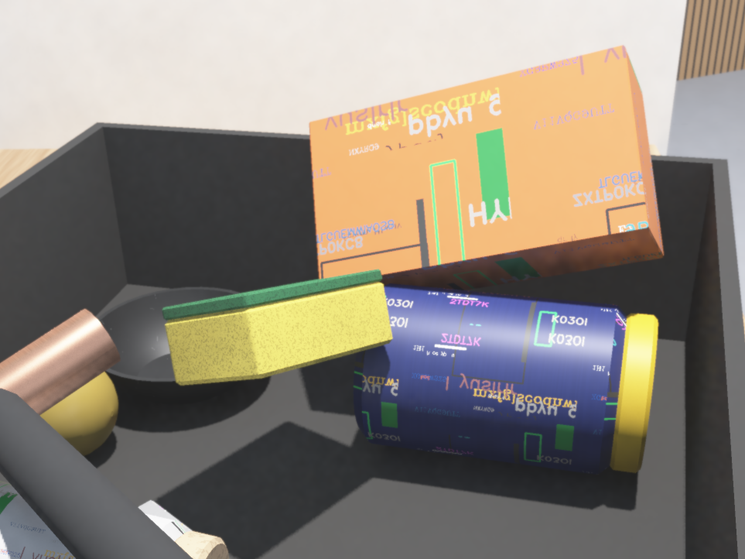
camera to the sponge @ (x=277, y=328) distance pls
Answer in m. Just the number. 0.444
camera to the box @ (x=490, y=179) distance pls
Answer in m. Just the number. 0.519
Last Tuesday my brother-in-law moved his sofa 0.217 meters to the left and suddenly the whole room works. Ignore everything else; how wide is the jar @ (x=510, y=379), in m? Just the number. 0.083
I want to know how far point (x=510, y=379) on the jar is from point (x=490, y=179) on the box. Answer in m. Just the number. 0.103
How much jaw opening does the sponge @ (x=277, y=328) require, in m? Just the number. 0.036
